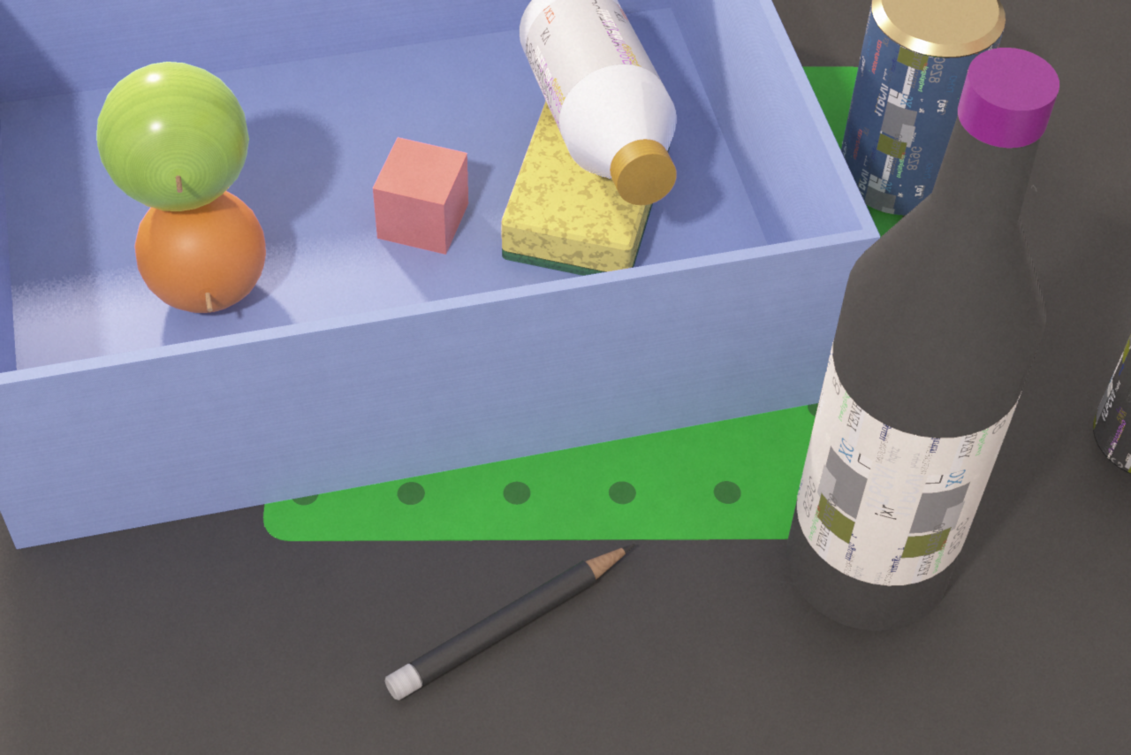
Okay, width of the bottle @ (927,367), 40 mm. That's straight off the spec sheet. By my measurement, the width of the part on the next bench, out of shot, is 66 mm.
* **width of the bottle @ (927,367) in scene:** 40 mm
